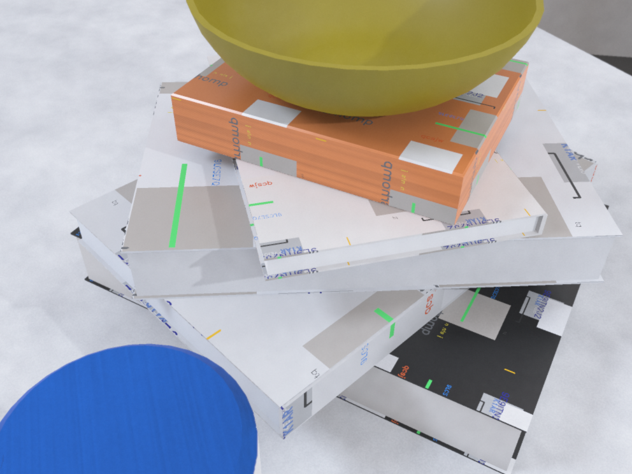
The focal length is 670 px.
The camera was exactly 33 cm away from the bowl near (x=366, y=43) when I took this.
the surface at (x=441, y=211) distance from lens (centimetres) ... 26.9
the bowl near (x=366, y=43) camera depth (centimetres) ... 33
